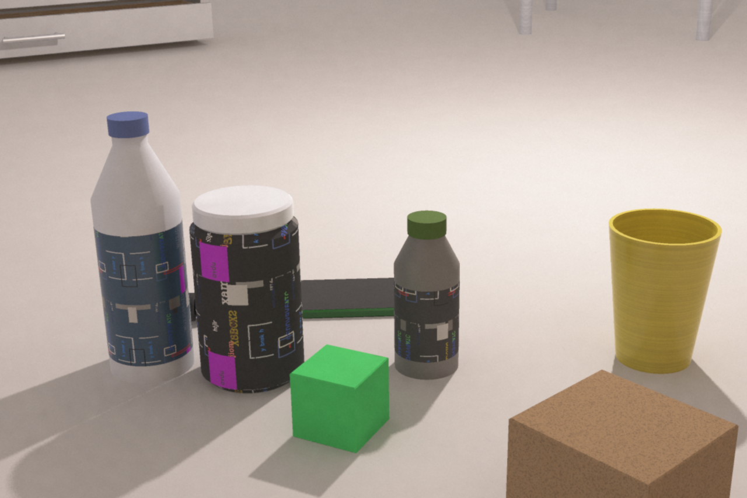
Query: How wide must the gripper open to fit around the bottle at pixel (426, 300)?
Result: 50 mm
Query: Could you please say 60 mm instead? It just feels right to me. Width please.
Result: 50 mm
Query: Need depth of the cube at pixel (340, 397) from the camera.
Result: 699 mm
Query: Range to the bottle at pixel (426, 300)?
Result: 783 mm
